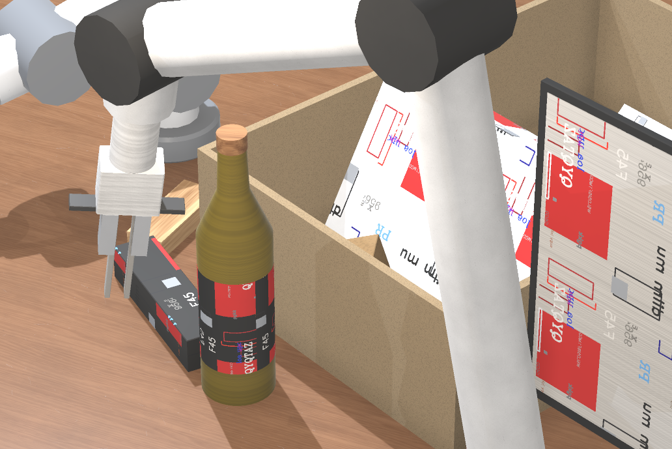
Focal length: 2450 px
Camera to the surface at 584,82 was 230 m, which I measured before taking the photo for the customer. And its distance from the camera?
I think there's been a mix-up: it looks like 2.94 m, not 230 m.
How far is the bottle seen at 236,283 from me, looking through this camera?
2.39 m
